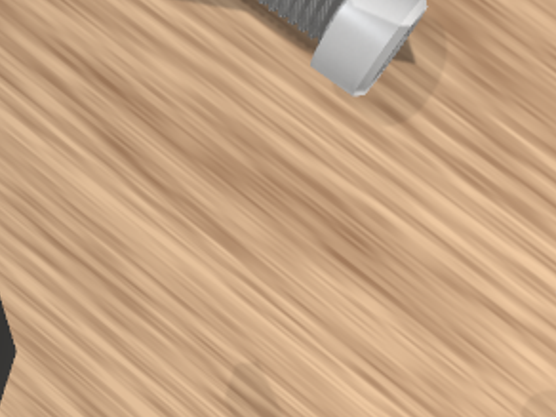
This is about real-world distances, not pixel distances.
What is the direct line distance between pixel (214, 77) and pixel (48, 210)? In the real scene, pixel (214, 77) and pixel (48, 210) are separated by 57 mm, point to point.
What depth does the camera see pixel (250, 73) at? Pixel (250, 73) has a depth from the camera of 165 mm.
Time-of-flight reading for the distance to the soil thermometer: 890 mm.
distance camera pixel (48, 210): The z-distance from the camera to pixel (48, 210) is 184 mm.
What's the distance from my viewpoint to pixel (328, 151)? The distance between the lens and pixel (328, 151) is 165 mm.
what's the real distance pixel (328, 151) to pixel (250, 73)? The distance from pixel (328, 151) to pixel (250, 73) is 26 mm.
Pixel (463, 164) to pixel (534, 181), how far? The 3D distance between pixel (463, 164) and pixel (534, 181) comes to 15 mm.
